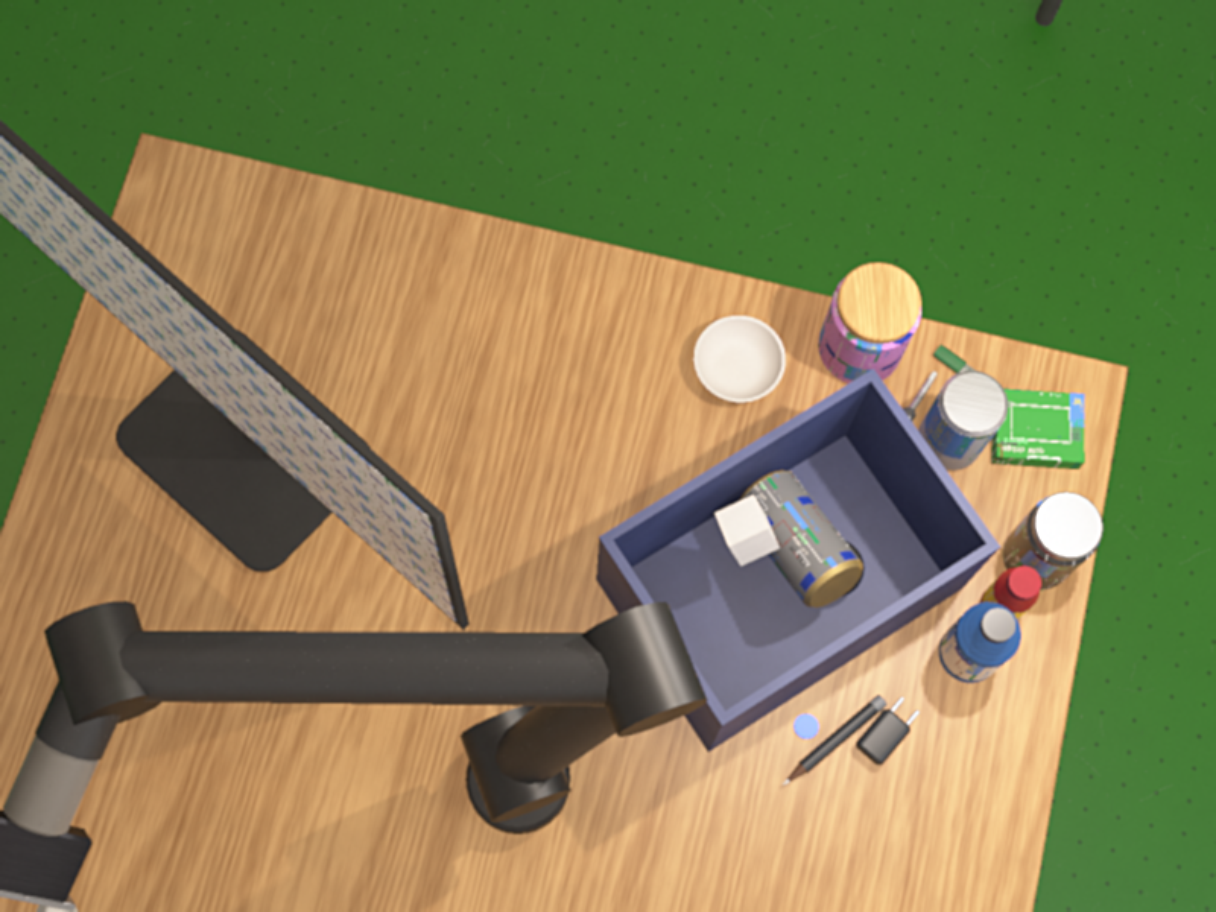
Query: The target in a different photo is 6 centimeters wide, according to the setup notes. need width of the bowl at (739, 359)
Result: 9 centimeters
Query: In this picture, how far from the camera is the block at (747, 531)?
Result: 173 centimeters
